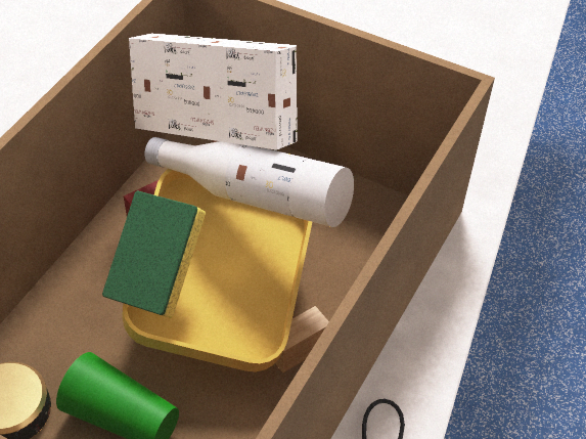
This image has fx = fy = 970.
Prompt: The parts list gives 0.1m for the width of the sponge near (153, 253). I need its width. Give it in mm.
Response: 100

